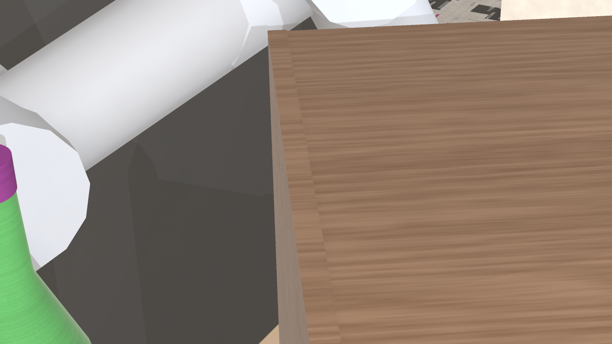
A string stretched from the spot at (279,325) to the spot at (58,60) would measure 8 in.
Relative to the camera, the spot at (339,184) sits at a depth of 17 in.
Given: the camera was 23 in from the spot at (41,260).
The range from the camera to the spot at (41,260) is 23 in.
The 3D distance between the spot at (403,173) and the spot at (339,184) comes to 1 in.
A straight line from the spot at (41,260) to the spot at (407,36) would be 9 in long.
